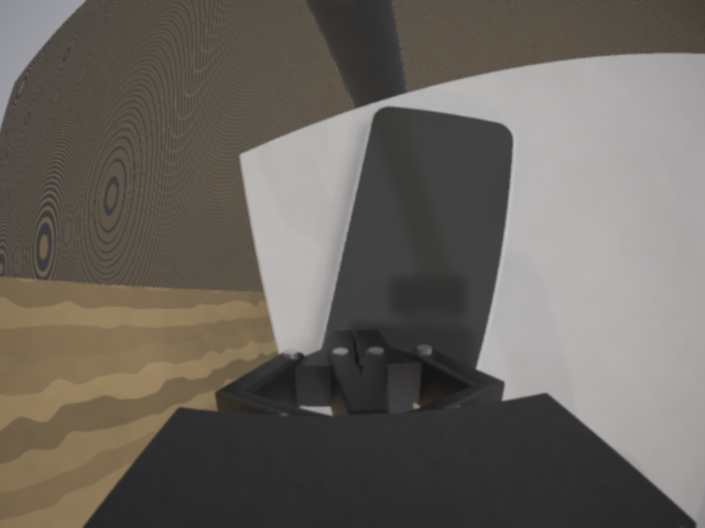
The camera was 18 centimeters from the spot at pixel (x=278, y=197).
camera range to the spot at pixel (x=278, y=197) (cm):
18
